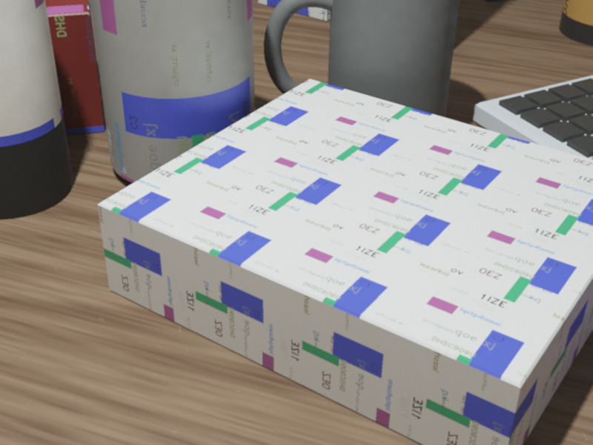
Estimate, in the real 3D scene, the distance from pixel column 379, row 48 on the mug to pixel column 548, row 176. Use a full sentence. From pixel column 379, row 48 on the mug to pixel column 548, row 176 it is 12 cm.
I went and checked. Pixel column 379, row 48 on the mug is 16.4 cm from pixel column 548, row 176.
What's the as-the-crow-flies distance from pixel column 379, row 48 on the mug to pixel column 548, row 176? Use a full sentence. In the real scene, pixel column 379, row 48 on the mug and pixel column 548, row 176 are separated by 16.4 cm, point to point.
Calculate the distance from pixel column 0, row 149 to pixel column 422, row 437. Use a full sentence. The segment joining pixel column 0, row 149 and pixel column 422, row 437 has a length of 32.1 cm.
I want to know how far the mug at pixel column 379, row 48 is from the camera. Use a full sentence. The depth of the mug at pixel column 379, row 48 is 59.4 cm.
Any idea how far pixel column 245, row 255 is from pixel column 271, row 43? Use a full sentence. A straight line from pixel column 245, row 255 to pixel column 271, row 43 would be 25 cm long.
